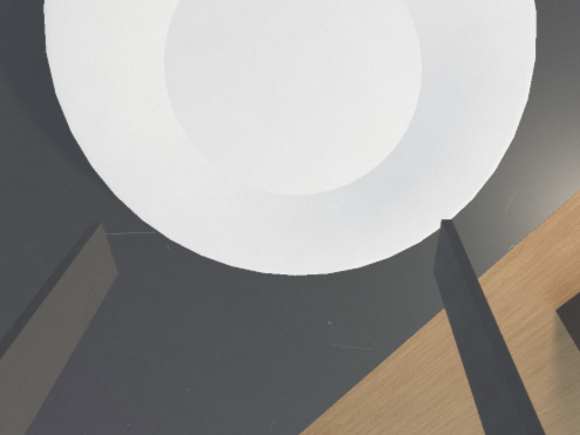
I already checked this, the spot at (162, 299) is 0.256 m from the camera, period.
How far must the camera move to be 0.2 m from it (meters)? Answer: 0.056 m
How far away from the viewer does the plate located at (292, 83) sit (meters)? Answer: 0.18 m
